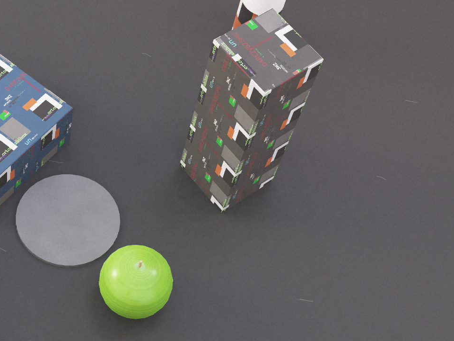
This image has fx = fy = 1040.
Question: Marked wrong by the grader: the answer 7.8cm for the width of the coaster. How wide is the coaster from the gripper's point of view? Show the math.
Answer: Depth ≈ 105.0 cm
Edge pixels: (15, 220), (119, 220)
Size in the image = 119 − 15 = 104 px
Real size = depth × size in the image / focal length = 105.0 × 104 / 1040 = 10.5 cm
